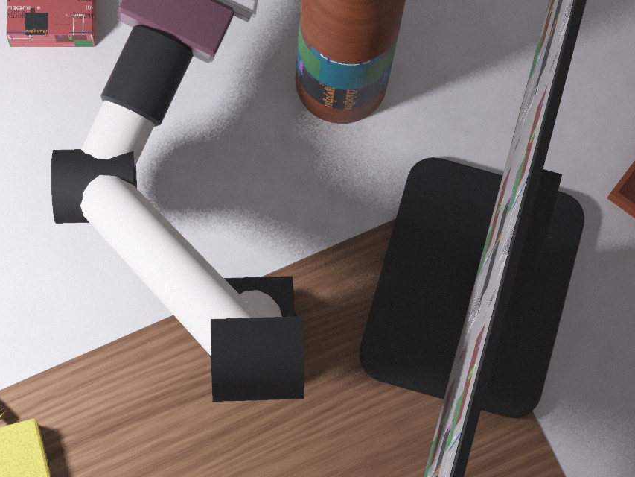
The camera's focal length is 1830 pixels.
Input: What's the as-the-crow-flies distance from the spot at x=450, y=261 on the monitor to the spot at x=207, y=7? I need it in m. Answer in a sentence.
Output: Between the spot at x=450, y=261 on the monitor and the spot at x=207, y=7, the distance is 0.33m.
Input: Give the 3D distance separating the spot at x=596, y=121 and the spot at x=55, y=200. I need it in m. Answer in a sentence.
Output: Between the spot at x=596, y=121 and the spot at x=55, y=200, the distance is 0.53m.
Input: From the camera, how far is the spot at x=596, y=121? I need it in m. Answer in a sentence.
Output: The spot at x=596, y=121 is at a depth of 1.74m.
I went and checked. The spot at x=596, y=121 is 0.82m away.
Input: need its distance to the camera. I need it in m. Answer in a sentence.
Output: The camera is separated from the spot at x=596, y=121 by 0.82m.
